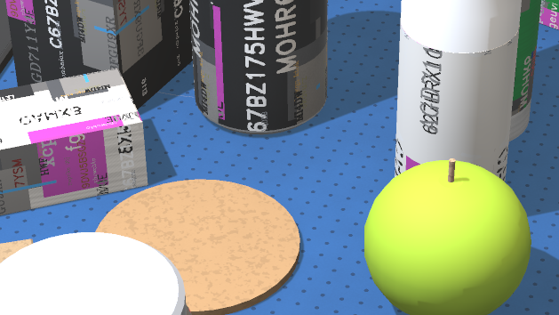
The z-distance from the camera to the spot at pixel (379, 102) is 801 mm.
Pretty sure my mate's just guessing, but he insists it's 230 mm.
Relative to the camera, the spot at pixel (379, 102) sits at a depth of 801 mm.
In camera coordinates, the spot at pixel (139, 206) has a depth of 729 mm.
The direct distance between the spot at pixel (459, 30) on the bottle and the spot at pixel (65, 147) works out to 187 mm.
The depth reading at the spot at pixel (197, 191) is 737 mm.
